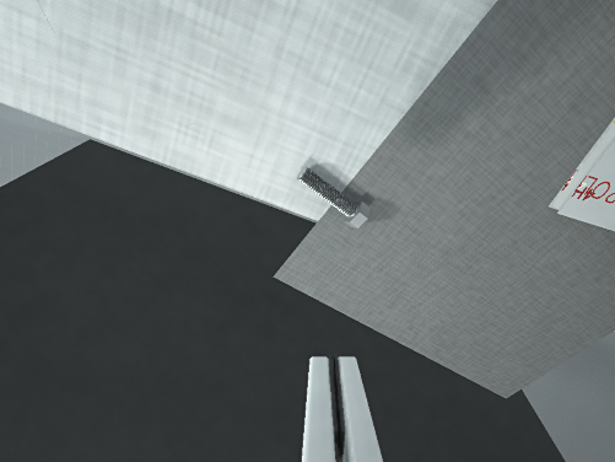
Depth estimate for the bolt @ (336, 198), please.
Somewhere near 0.212 meters.

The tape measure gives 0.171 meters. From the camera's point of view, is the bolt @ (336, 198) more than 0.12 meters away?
yes

